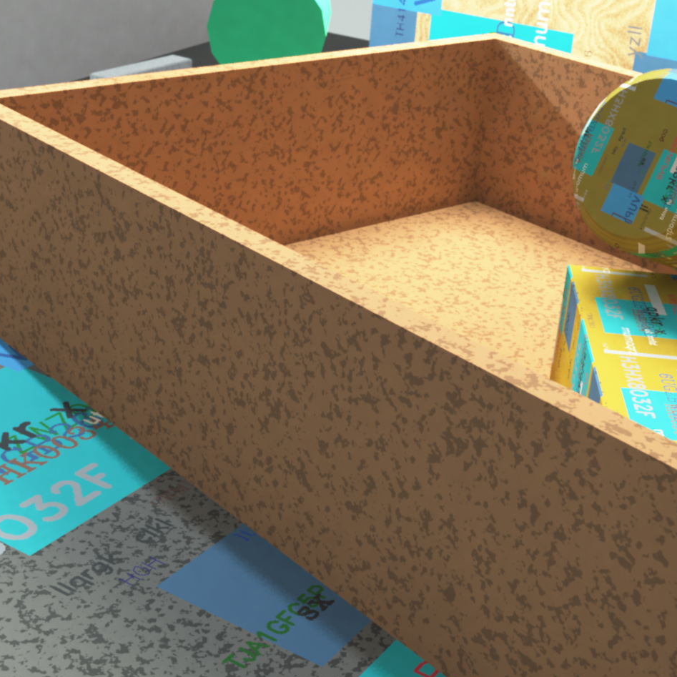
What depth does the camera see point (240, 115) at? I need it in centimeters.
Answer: roughly 75.1 cm
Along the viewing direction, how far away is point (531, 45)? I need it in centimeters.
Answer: roughly 86 cm
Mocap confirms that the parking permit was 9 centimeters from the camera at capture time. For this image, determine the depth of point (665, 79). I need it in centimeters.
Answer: roughly 56.3 cm
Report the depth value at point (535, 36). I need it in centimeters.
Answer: roughly 121.6 cm
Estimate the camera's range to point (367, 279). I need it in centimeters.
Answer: roughly 77 cm
